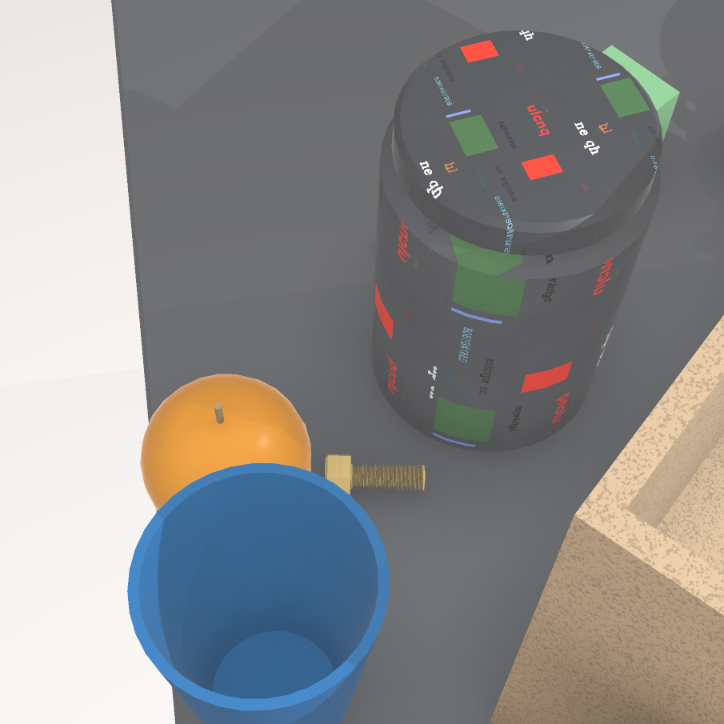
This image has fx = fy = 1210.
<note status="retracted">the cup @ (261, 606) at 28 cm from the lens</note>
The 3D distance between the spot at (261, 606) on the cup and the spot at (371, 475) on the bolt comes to 6.9 cm.
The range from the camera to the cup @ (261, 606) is 40.6 cm.
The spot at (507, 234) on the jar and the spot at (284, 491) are 9.9 cm apart.
